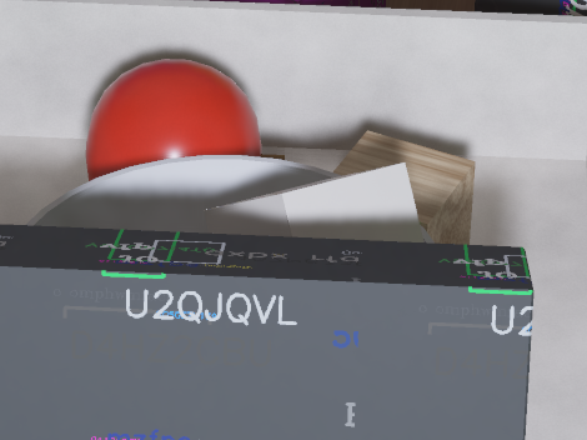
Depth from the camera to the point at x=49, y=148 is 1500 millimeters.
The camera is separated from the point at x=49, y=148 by 1500 millimeters.
